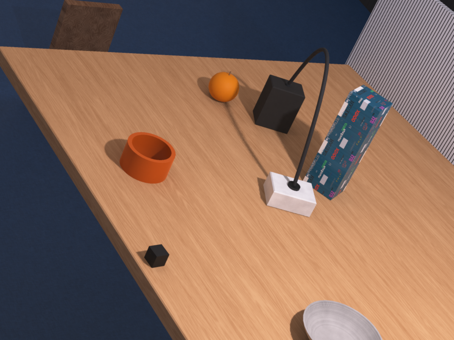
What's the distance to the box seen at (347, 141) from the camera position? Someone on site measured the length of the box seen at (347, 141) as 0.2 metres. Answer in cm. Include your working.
Physical size = 20.0 cm (as stated)
Edges: (318, 191), (374, 92)
Apparent size = √((374 - 318)² + (191 - 92)²) = 114 px
Focal length ≈ 910 px
Distance from the camera = focal length × physical size / apparent size = 910 × 20.0 / 114 = 159.6 cm
